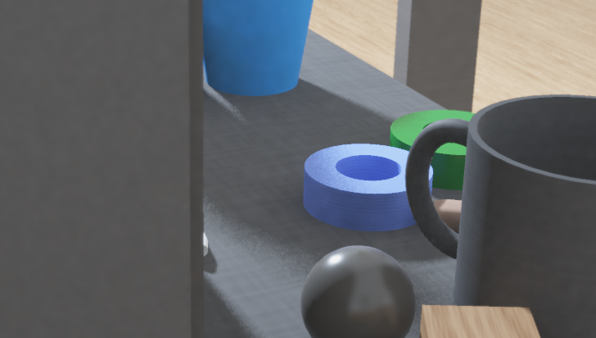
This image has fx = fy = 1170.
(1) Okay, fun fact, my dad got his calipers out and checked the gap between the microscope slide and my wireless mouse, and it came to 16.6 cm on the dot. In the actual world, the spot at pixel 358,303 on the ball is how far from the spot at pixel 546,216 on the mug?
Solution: 7.3 cm.
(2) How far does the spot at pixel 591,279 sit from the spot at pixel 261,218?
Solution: 19.4 cm.
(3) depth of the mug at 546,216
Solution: 39.7 cm.
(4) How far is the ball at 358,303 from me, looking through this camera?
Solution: 41.6 cm.
